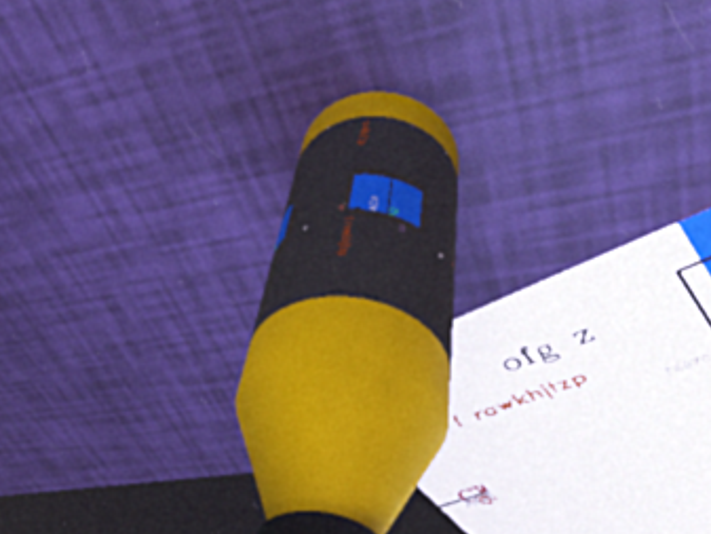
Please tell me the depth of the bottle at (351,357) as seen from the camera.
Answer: 20 centimetres.
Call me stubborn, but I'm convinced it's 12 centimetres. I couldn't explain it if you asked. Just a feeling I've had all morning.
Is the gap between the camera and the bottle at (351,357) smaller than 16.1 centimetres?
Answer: No.
